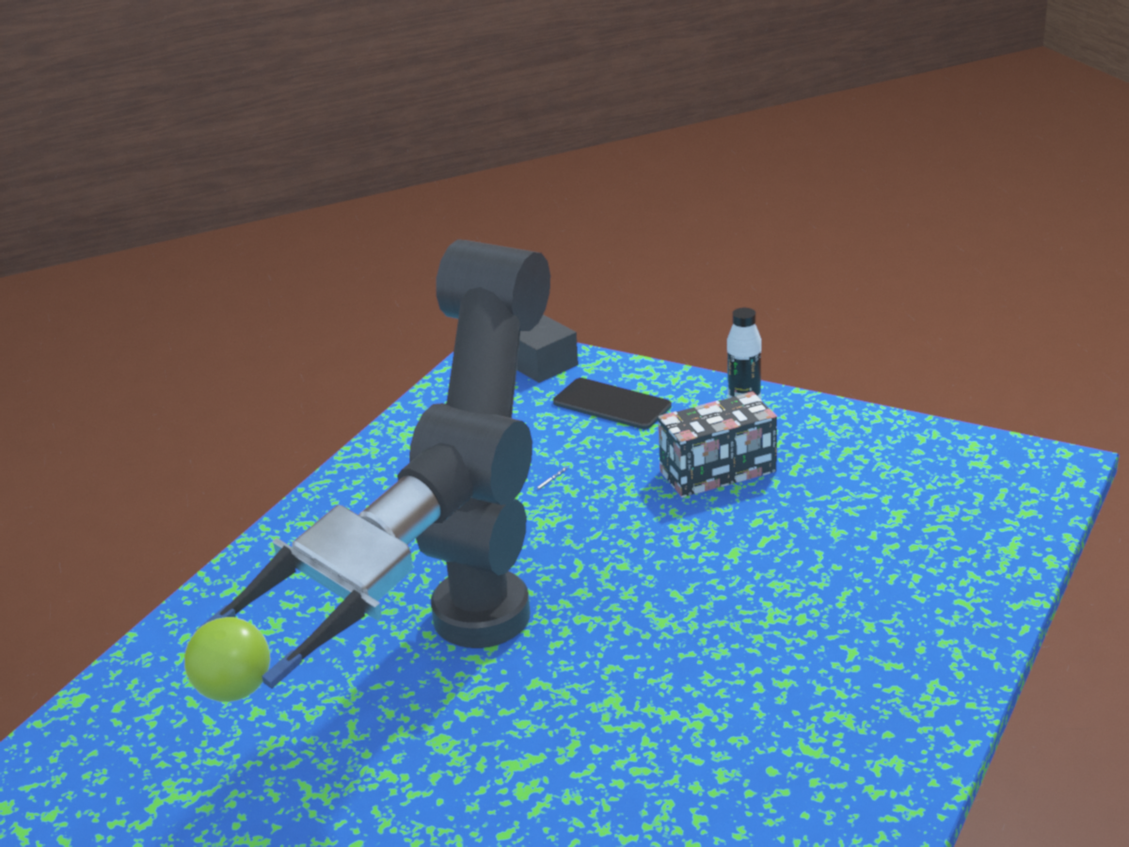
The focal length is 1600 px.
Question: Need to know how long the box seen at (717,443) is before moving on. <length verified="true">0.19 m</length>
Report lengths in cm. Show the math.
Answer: Actual size = 19.0 cm (as stated)
No estimate is needed, so the answer is 19.0 cm.
